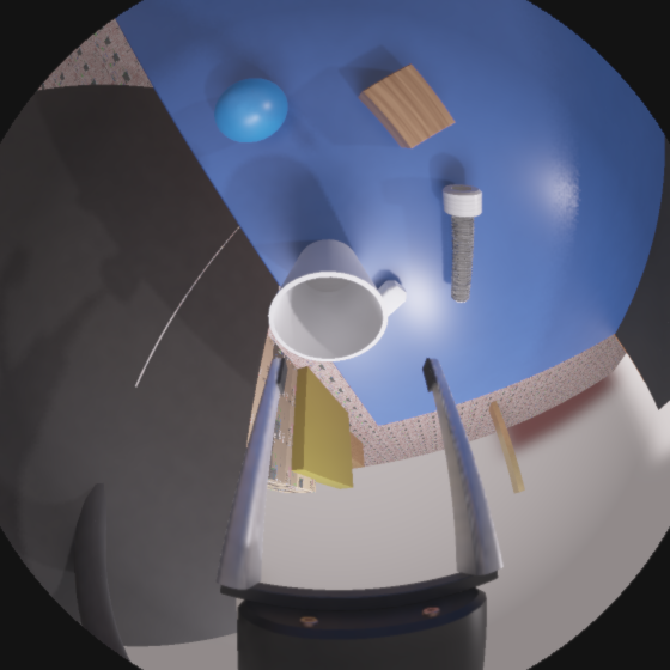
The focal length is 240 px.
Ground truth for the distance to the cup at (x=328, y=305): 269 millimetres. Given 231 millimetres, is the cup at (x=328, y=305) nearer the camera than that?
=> no
